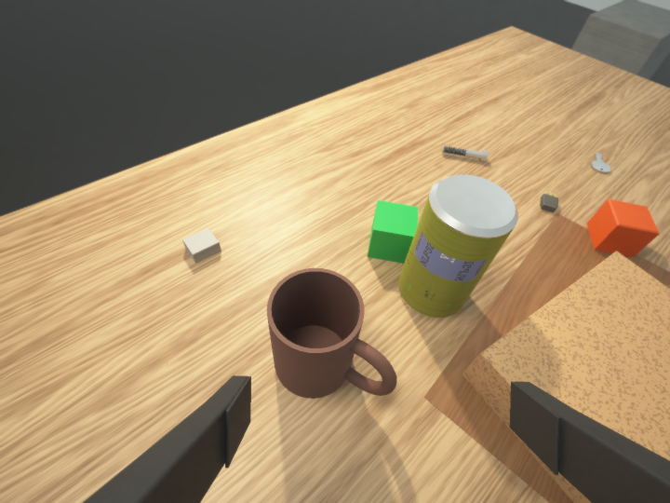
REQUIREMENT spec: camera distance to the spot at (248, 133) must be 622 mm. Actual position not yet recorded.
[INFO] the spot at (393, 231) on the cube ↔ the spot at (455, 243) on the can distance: 95 mm
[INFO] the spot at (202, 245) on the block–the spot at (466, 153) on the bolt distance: 363 mm
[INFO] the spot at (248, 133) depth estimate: 512 mm
